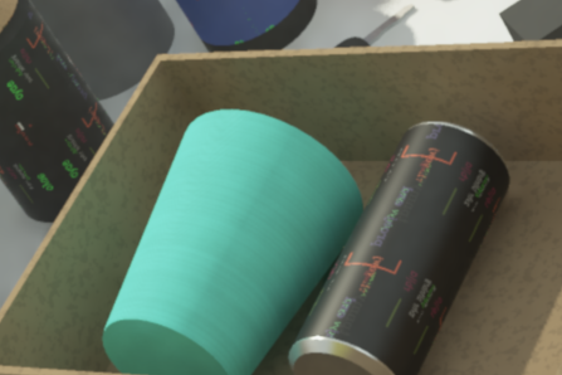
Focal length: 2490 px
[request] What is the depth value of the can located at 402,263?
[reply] 106.7 centimetres.
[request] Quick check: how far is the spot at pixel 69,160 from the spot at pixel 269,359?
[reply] 18.3 centimetres.
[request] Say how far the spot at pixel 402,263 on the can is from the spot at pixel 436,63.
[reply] 10.8 centimetres.
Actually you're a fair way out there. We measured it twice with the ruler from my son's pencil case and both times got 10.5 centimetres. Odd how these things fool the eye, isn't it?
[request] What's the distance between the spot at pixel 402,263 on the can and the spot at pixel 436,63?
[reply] 10.5 centimetres.
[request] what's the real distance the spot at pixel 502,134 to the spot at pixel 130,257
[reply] 18.6 centimetres.
